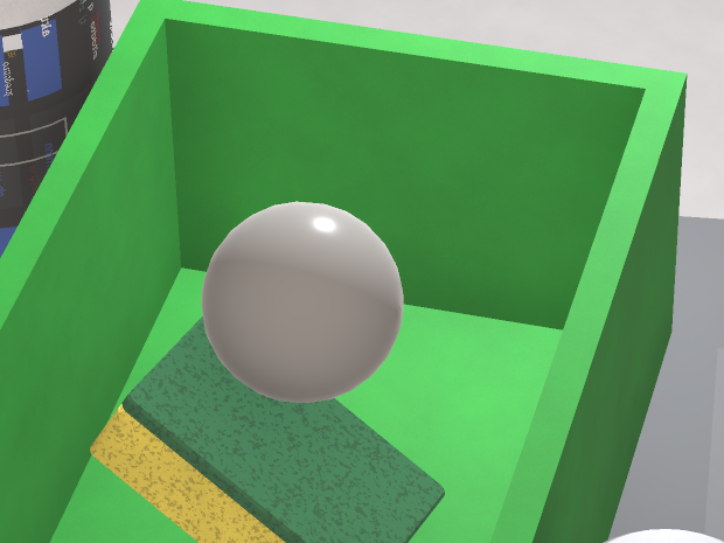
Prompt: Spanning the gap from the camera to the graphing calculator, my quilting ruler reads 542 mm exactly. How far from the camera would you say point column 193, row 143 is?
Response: 1264 mm

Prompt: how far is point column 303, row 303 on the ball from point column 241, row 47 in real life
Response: 161 mm

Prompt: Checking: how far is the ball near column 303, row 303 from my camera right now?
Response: 1098 mm

